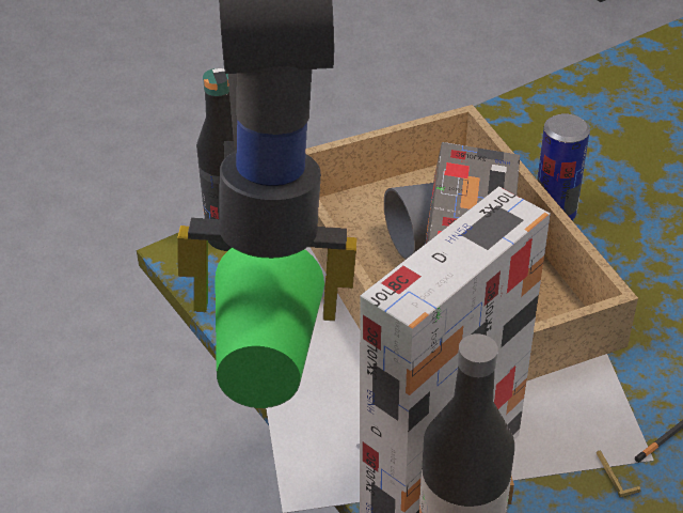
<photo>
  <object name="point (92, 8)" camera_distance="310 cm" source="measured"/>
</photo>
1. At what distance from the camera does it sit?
310 cm
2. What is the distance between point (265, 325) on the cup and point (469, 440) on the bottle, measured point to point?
around 18.5 cm
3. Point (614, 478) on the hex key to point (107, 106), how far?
around 194.5 cm
